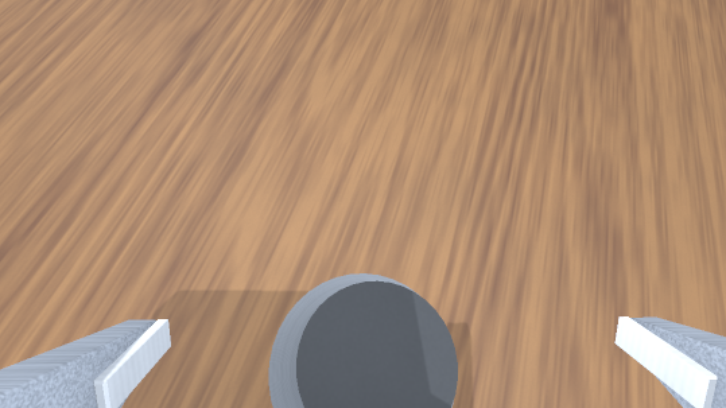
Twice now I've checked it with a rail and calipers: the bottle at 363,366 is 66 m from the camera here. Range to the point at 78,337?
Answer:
It's roughly 151 millimeters from the lens.
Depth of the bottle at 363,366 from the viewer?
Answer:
It looks closer to 66 millimeters, so I'd double-check that 66 m.
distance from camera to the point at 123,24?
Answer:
231 millimeters, roughly.
